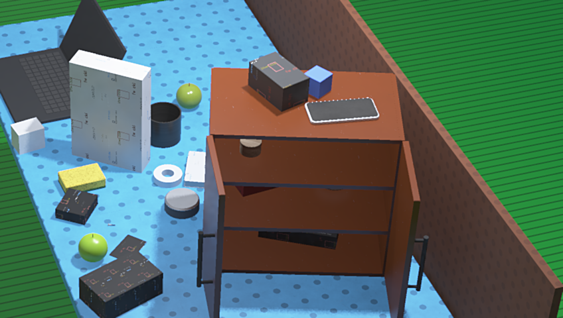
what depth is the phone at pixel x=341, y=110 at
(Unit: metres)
Approx. 3.44 meters
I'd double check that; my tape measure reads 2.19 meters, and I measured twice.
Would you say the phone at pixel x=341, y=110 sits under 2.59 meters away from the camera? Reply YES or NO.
YES
